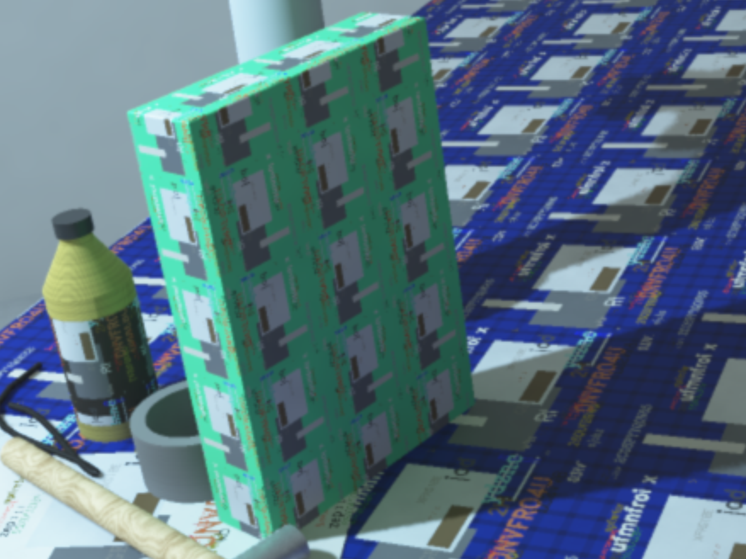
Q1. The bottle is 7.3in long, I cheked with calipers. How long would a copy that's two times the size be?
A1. 14.6in

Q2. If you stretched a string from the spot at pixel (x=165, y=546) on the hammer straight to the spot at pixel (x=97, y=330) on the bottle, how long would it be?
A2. 8.3in

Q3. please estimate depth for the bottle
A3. 42.8in

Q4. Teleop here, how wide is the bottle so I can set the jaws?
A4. 2.6in

